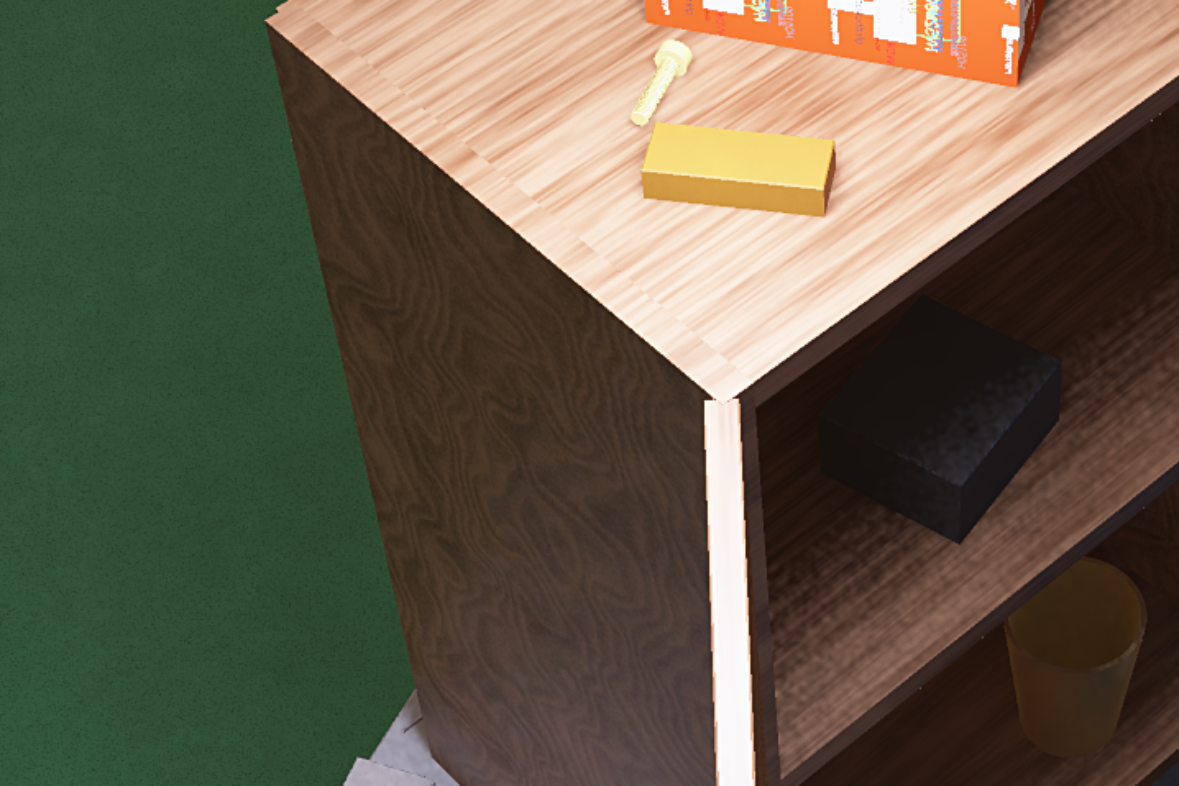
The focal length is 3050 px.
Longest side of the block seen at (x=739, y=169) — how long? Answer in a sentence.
I make the block seen at (x=739, y=169) about 0.08 m.
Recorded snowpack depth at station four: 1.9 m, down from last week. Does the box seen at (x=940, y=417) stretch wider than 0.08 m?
Yes.
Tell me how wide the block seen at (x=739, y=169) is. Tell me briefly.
About 0.03 m.
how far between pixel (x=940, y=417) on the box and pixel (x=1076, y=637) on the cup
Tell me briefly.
Just about 0.32 m.
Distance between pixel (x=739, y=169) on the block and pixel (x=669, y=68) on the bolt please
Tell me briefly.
0.08 m or so.
